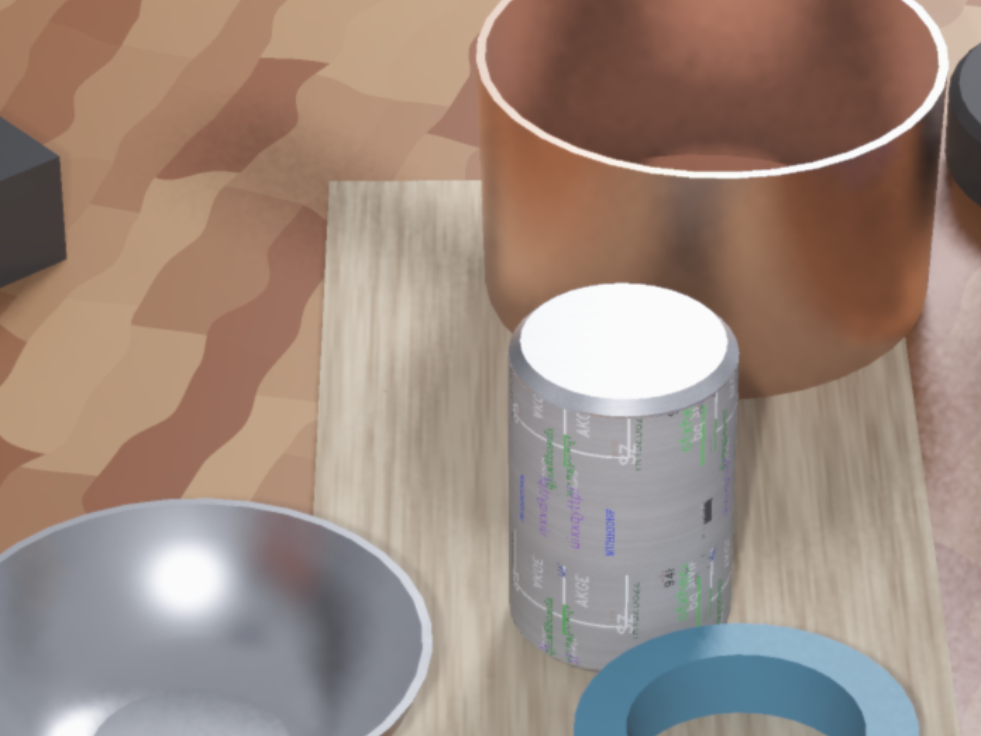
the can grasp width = 0.07m
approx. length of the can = 0.12m
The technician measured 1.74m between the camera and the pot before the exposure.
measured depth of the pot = 1.74m
